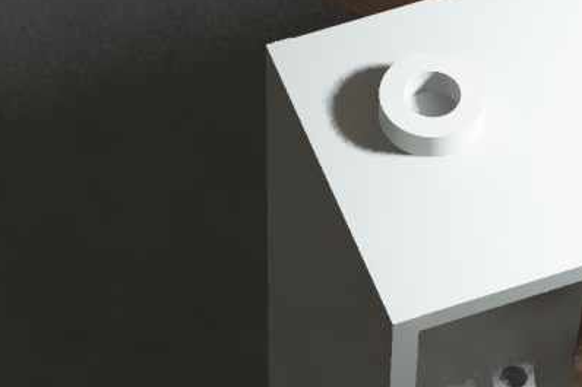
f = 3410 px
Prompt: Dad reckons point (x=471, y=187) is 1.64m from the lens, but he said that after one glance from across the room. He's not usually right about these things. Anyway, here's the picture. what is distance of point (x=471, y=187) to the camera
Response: About 1.89m.

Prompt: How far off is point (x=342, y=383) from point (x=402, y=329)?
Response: Somewhere around 0.18m.

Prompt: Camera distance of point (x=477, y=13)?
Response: 1.96m or so.

